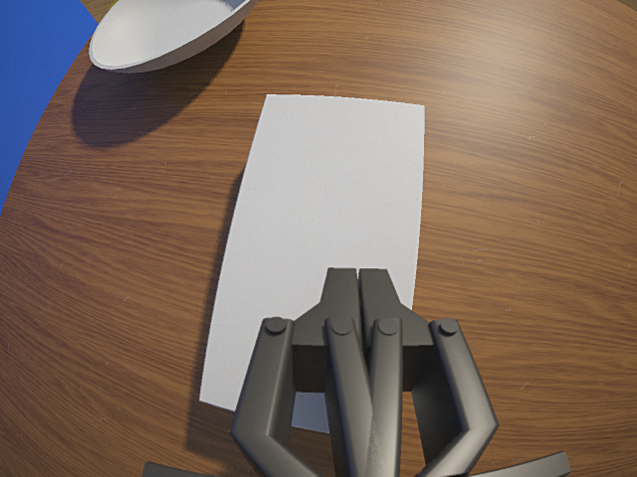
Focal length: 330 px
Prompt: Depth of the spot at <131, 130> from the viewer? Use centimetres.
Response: ~18.9 cm.

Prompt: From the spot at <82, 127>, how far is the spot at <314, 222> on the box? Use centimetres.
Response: ~21.7 cm.

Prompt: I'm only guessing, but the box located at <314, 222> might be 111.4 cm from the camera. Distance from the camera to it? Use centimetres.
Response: ~12.4 cm.

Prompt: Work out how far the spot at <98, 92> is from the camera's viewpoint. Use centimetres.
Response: ~20.9 cm.

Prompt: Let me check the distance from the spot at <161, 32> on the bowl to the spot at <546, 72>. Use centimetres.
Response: ~29.7 cm.

